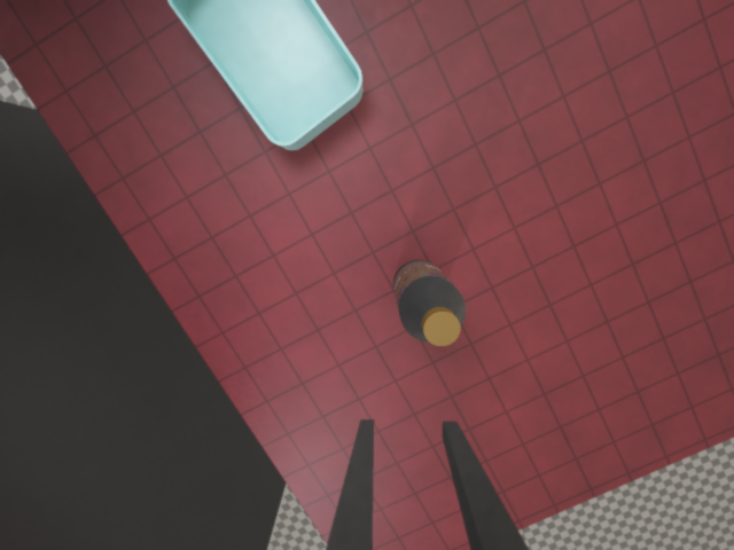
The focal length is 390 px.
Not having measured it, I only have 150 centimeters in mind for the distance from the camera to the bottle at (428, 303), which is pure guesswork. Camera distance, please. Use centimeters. 34 centimeters.
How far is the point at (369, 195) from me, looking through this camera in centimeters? 46 centimeters.
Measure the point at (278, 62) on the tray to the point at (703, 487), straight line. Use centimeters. 201 centimeters.
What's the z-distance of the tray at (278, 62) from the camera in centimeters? 43 centimeters.
